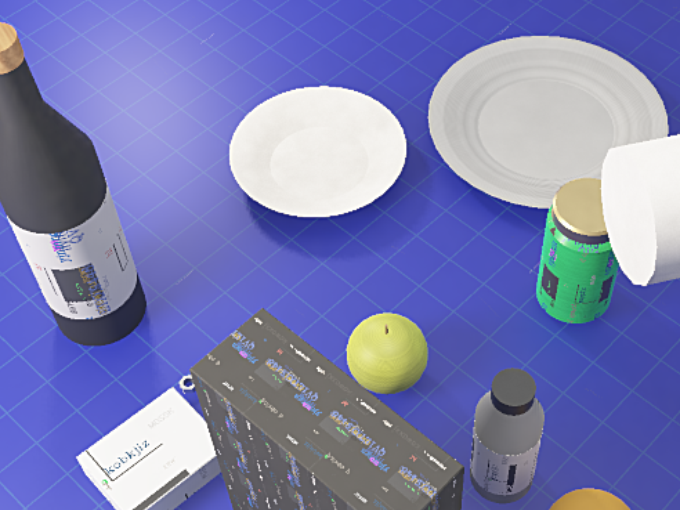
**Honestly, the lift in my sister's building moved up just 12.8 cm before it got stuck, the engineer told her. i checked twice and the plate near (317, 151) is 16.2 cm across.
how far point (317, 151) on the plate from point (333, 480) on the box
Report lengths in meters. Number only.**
0.489

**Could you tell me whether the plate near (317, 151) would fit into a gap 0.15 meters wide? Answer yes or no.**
No.

